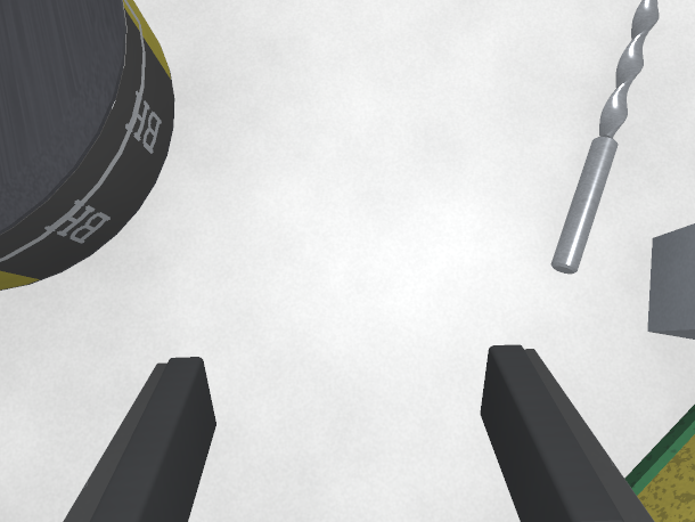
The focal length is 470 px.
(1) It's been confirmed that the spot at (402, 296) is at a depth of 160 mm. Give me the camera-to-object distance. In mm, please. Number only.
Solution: 160
